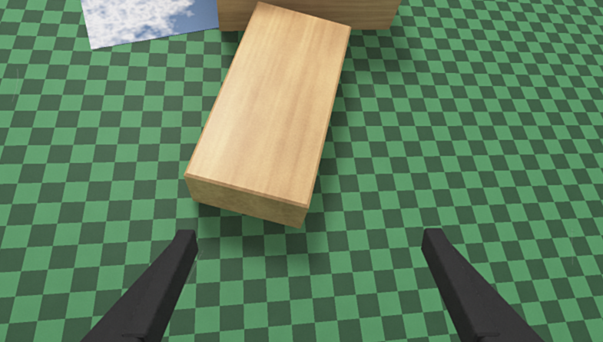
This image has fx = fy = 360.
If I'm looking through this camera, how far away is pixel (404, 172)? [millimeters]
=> I'd say 200 mm.
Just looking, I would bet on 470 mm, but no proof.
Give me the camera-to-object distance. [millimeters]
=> It's roughly 200 mm from the lens.
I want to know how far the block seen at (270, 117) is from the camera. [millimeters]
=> Depth: 168 mm.
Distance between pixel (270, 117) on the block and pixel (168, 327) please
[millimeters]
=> Approximately 100 mm.
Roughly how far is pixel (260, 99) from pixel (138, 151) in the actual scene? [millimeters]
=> ~69 mm
